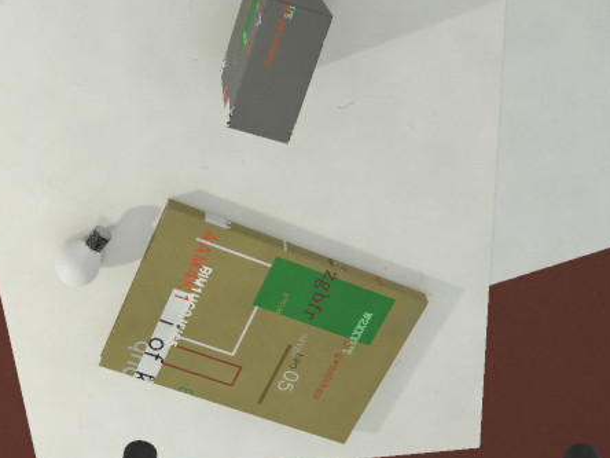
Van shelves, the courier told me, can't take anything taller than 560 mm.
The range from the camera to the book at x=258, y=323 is 545 mm.
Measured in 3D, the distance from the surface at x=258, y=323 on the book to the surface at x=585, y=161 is 223 mm.
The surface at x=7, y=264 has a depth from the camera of 520 mm.
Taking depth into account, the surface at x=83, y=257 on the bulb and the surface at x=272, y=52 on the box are 189 mm apart.
